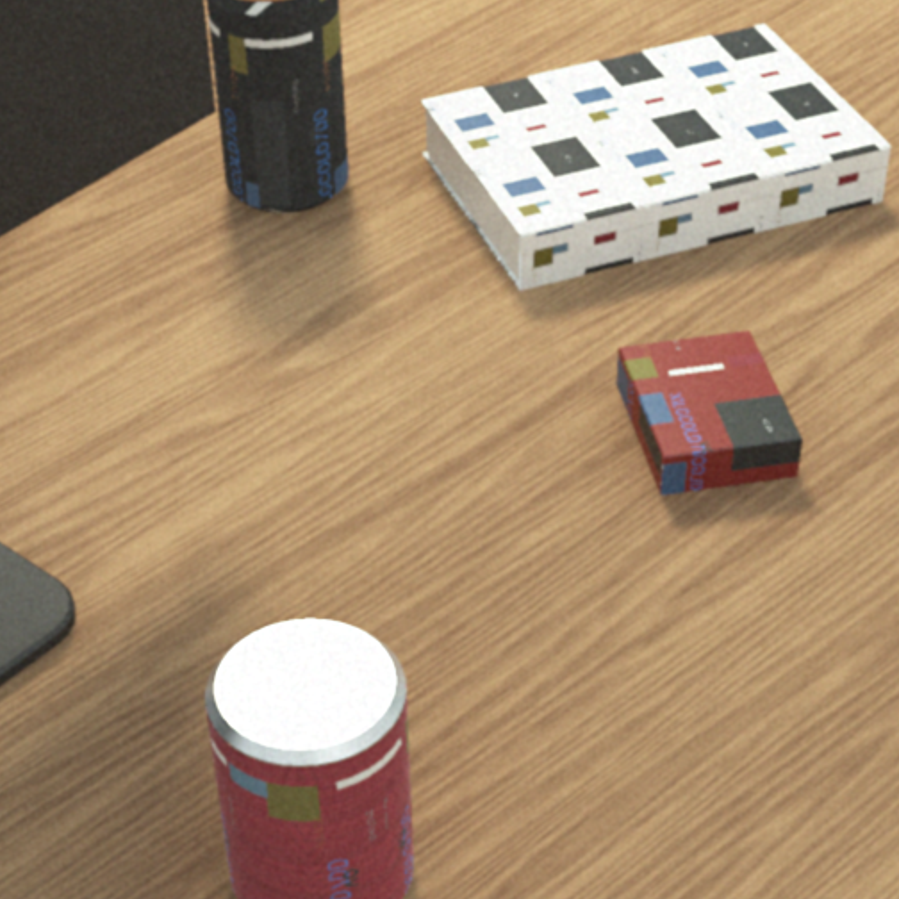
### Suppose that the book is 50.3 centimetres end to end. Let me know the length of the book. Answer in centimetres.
50.3 centimetres

